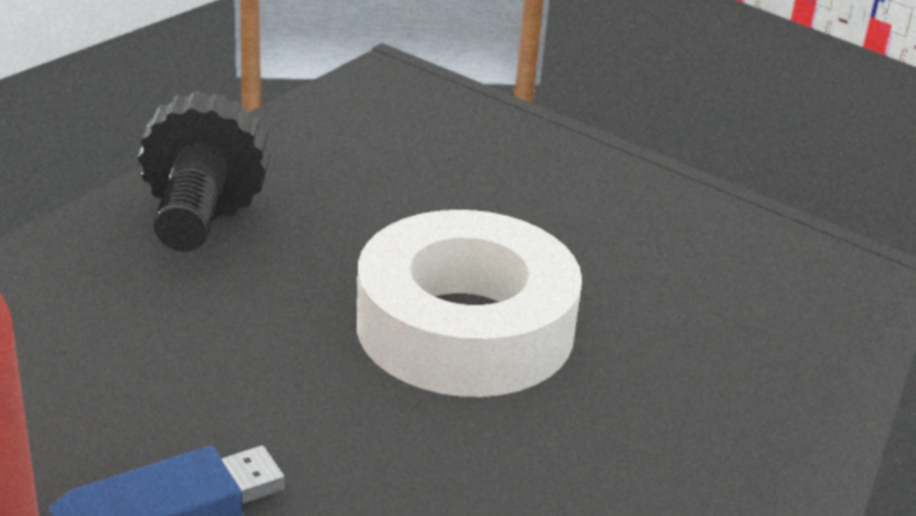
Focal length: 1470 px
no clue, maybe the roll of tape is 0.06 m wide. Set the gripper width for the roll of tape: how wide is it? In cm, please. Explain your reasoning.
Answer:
Depth: about 38.4 cm
Edges: (357, 303), (577, 303)
Span in pixels = 577 - 357 = 220 px
True span = depth * span in pixels / focal length = 38.4 * 220 / 1470 = 5.7 cm
